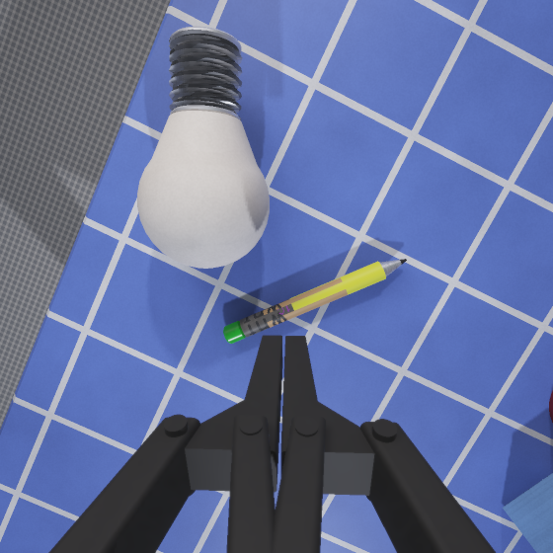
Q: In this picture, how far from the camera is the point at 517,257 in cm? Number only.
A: 16.5
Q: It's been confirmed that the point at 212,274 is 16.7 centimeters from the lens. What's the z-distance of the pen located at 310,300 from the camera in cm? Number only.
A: 16
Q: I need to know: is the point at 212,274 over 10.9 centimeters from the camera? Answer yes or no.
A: Yes.
